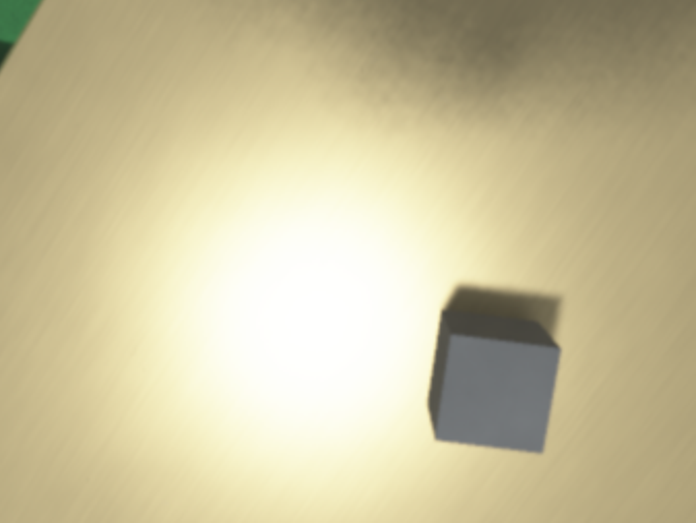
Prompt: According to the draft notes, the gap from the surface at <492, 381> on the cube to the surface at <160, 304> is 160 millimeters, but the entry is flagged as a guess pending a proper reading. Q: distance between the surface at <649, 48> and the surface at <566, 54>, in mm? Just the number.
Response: 36

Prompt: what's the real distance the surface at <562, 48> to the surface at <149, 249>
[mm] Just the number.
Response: 203

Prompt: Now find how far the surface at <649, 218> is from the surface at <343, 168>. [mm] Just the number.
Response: 140

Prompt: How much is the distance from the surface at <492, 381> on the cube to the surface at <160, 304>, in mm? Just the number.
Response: 153

